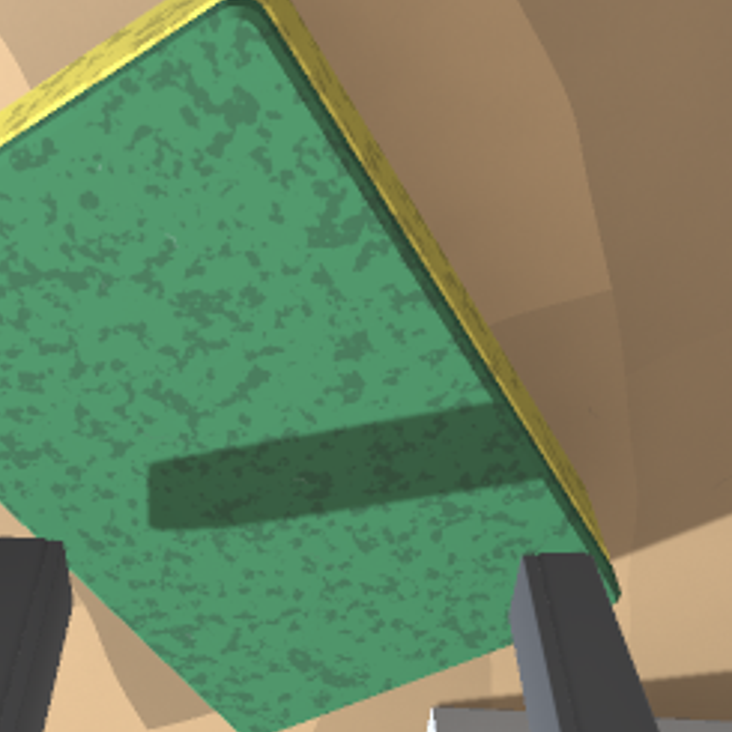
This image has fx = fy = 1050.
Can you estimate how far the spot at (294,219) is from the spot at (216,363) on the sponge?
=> 22 mm
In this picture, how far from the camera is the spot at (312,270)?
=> 125 mm
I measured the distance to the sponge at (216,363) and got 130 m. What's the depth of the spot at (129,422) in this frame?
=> 136 mm
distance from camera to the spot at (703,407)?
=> 173 mm
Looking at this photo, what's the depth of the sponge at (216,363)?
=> It looks closer to 132 mm, so I'd double-check that 130 m.
